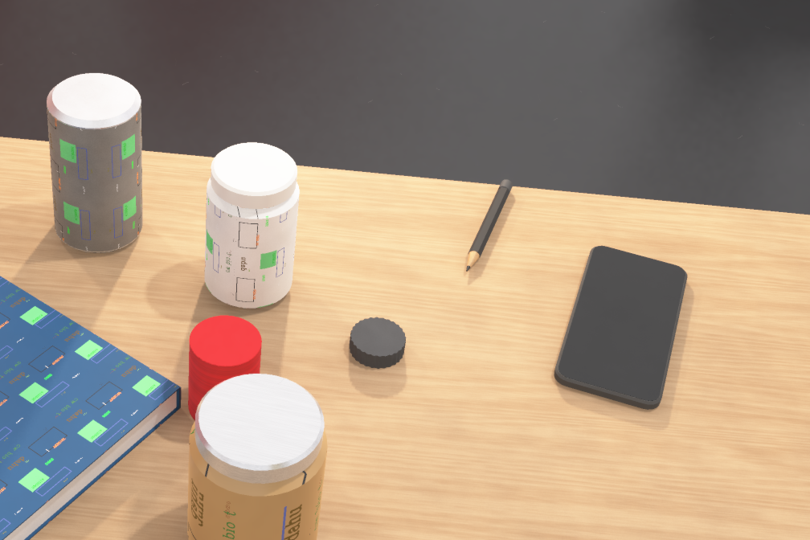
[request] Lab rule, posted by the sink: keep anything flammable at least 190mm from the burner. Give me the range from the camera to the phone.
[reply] 1008mm
